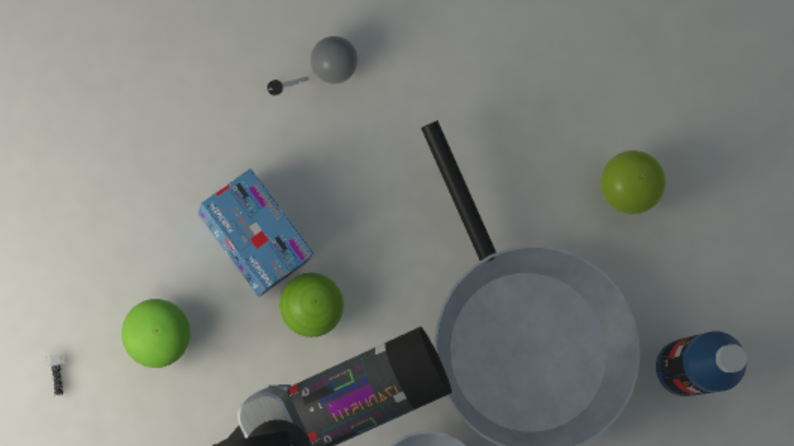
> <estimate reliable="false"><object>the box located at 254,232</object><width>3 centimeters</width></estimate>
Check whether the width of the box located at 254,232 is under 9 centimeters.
yes
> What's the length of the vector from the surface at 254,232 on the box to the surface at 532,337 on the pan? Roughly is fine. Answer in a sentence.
I'd say 36 centimeters.
